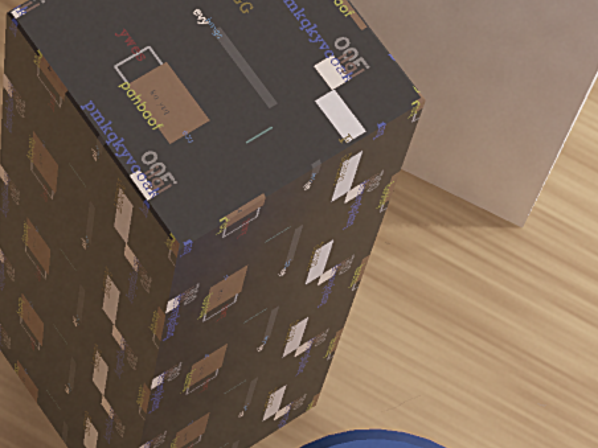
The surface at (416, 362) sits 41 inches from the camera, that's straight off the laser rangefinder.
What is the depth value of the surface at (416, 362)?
Using the given value, 41 inches.

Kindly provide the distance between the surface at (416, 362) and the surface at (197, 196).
11 inches

